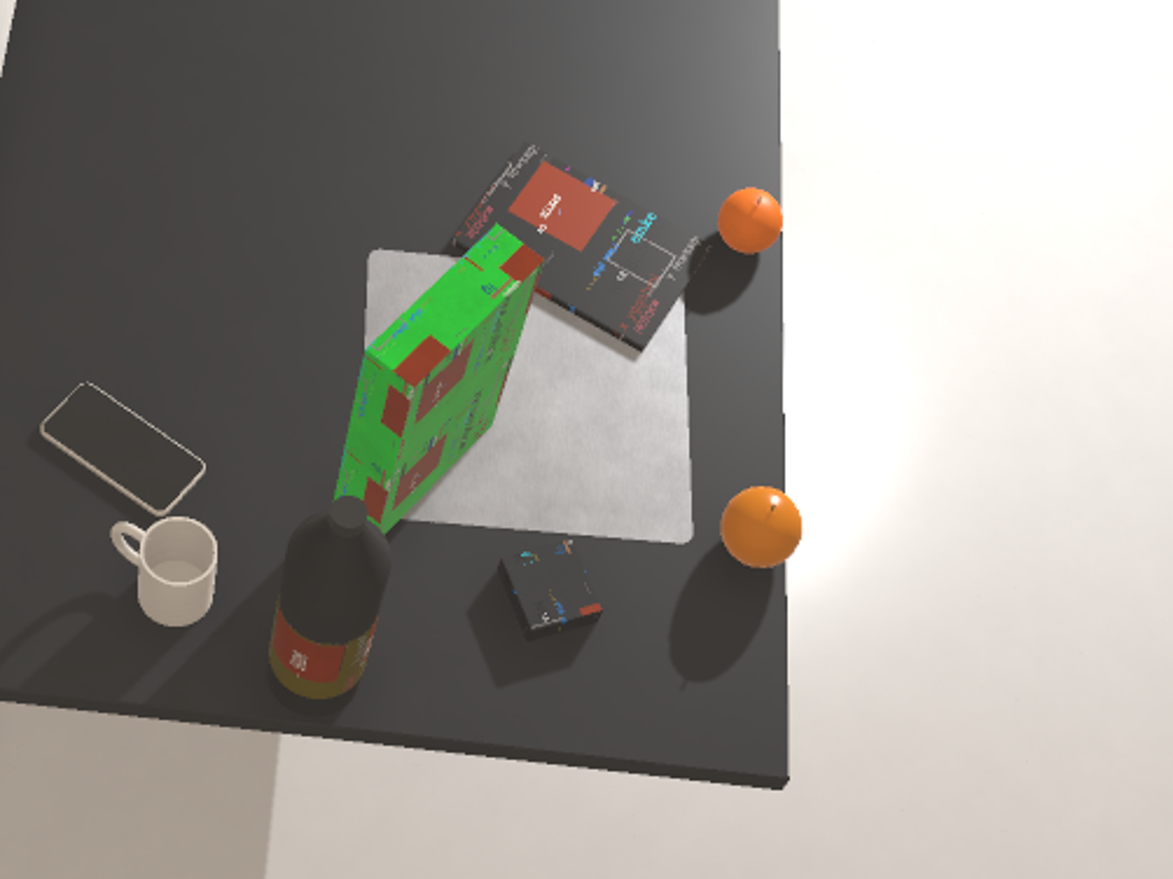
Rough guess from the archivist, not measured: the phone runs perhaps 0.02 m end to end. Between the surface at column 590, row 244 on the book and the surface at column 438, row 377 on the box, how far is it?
0.46 m.
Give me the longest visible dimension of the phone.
0.15 m.
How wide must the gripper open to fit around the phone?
0.07 m.
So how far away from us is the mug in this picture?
2.03 m.
